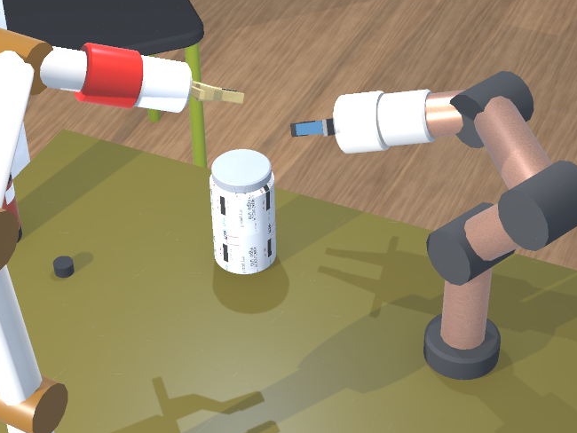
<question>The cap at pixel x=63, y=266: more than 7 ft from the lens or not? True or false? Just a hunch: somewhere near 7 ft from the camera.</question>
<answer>False.</answer>
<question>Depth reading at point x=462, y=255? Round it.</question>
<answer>5 ft.</answer>
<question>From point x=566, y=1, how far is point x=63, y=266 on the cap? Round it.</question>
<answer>7 ft.</answer>
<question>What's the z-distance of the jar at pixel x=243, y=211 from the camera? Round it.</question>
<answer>5 ft.</answer>
